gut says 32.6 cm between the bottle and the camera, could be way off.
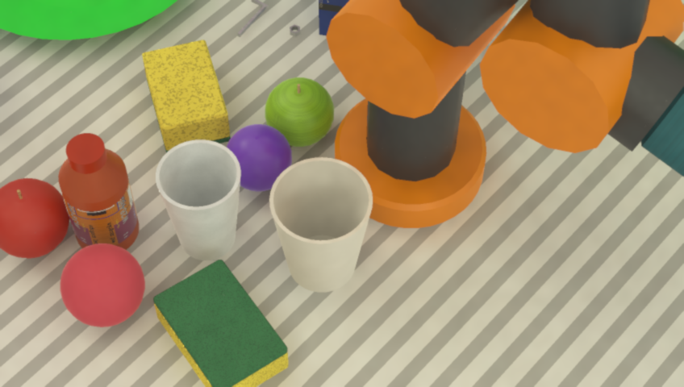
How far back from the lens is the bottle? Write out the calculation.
Real size: about 5.2 cm
Edge pixels: (65, 201), (129, 185)
Size in pixels = sqrt((129 - 65)^2 + (201 - 185)^2) = 66 px
Focal length: about 1300 px
Depth = focal length * real size / size in pixels = 1300 * 5.2 / 66 = 102.4 cm
